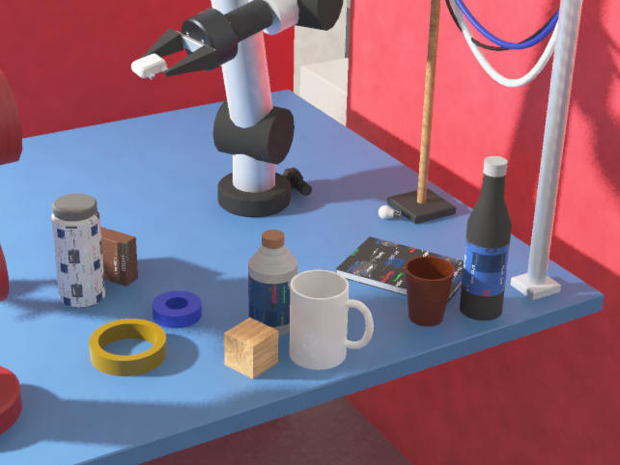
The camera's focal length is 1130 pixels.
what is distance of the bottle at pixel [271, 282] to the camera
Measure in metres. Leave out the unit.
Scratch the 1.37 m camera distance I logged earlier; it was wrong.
1.49
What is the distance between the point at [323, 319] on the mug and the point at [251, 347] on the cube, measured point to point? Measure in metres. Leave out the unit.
0.1
